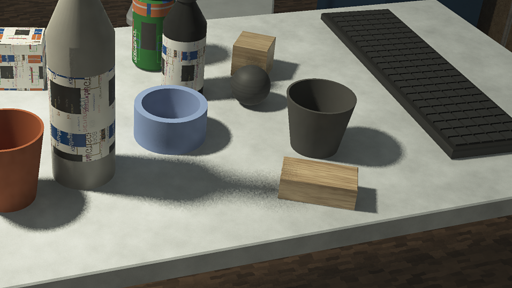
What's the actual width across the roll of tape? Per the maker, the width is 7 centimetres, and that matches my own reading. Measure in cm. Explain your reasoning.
Physical size ≈ 7.0 cm (given)
There's nothing to calculate: the width is 7.0 cm.
